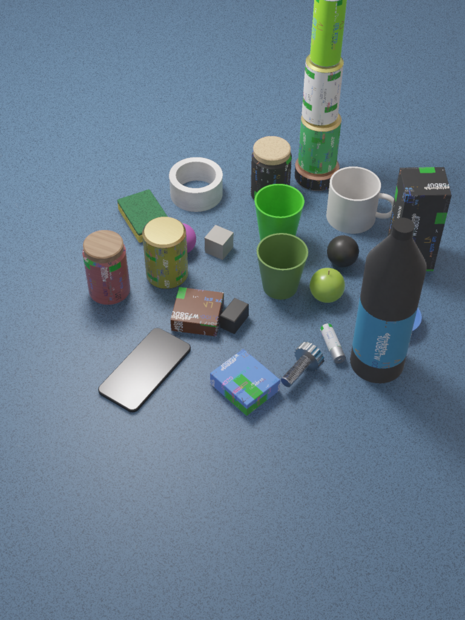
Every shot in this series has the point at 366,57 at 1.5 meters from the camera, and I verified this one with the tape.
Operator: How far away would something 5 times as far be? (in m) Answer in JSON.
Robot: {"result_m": 7.5}
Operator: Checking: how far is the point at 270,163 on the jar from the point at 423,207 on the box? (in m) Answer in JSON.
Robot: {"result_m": 0.2}
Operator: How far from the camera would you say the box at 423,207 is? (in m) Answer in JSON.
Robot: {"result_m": 1.1}
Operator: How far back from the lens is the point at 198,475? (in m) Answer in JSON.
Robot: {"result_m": 1}
